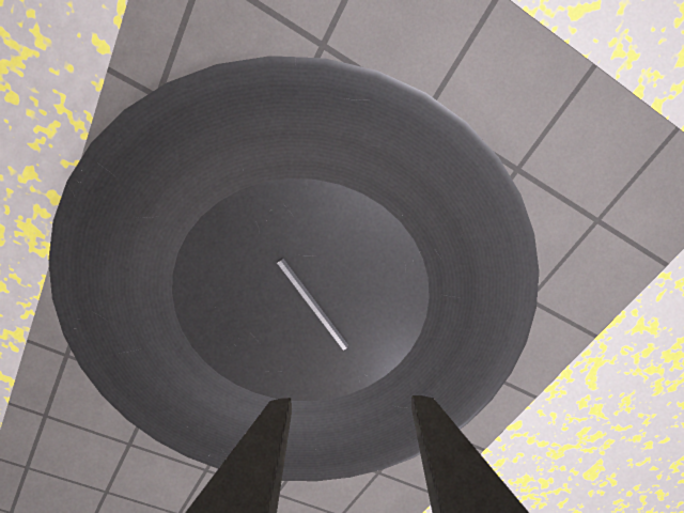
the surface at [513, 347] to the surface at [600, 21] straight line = 16.7 cm
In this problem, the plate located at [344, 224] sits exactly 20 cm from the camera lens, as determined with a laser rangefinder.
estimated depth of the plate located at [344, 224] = 20 cm
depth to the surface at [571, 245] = 21.2 cm
